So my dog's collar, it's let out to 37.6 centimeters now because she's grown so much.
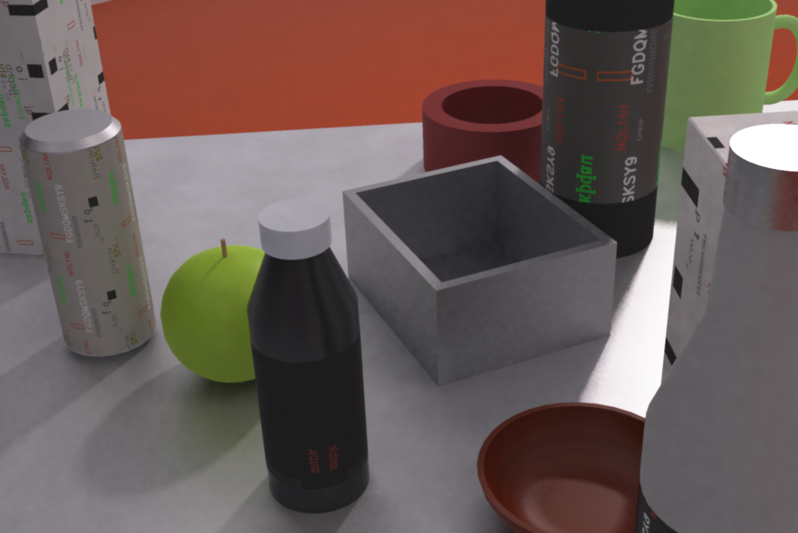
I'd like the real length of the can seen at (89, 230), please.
Approximately 13.9 centimeters.

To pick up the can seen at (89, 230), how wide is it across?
Approximately 5.2 centimeters.

